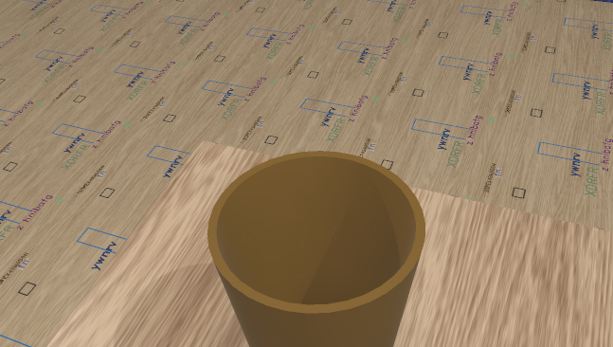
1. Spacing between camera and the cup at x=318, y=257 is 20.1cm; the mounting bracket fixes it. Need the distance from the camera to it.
20.1cm
